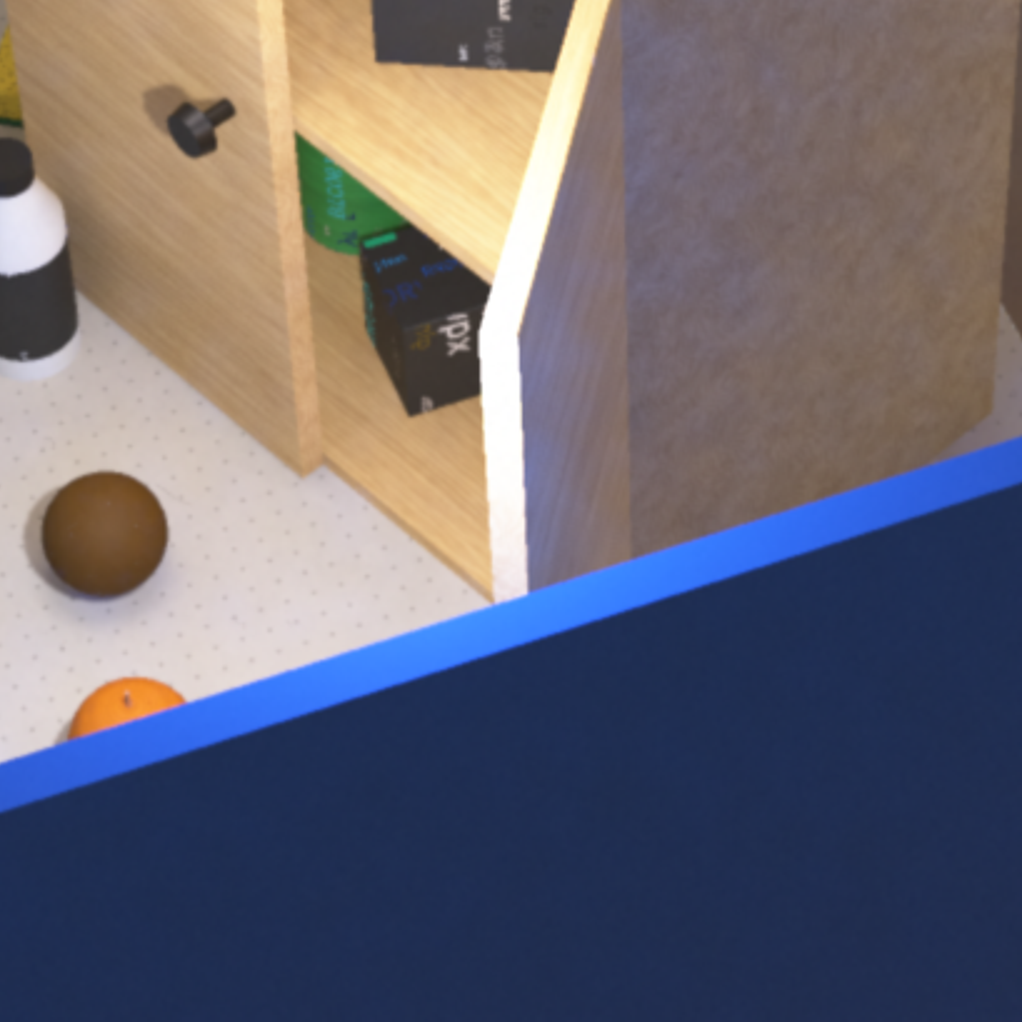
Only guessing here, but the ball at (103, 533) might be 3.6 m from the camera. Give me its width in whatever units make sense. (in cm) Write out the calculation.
Distance: about 236.2 cm
Endpoints: (41, 534), (166, 534)
Size in the image = 166 - 41 = 125 px
Focal length: about 4850 px
True size = distance * size in the image / focal length = 236.2 * 125 / 4850 = 6.1 cm
